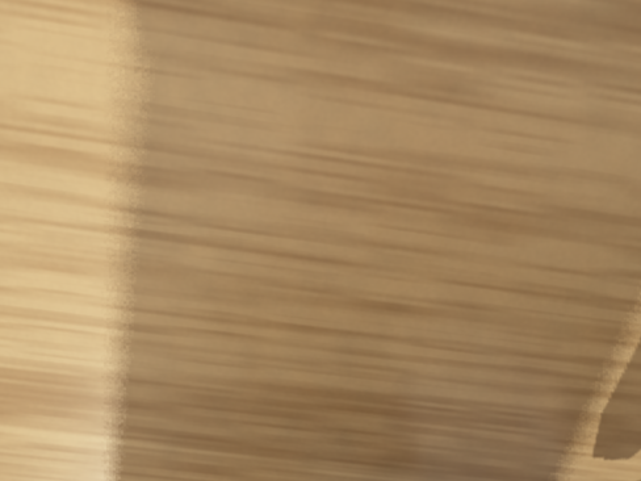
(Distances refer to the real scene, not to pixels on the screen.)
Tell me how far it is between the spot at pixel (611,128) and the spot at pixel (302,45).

3.7 cm

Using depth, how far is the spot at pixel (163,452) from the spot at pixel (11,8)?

6.3 cm

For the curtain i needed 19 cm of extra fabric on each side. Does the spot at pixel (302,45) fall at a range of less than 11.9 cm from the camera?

yes

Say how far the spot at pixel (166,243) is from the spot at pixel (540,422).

5.9 cm

